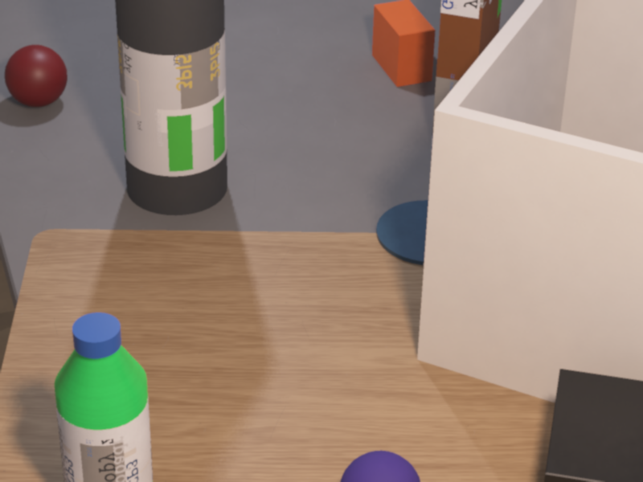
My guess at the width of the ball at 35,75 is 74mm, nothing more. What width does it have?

approximately 57mm

